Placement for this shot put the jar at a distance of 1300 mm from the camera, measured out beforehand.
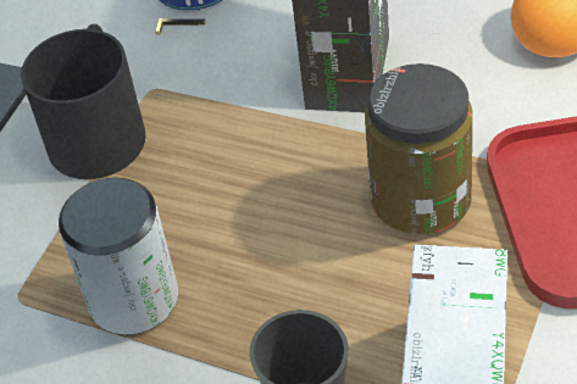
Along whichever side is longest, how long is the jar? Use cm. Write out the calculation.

Depth = 130.0 cm (from the question)
Edges: (419, 64), (419, 233)
Size in pixels = 233 - 64 = 169 px
Focal length ≈ 1230 px
Physical size = depth * size in pixels / focal length = 130.0 * 169 / 1230 = 17.9 cm
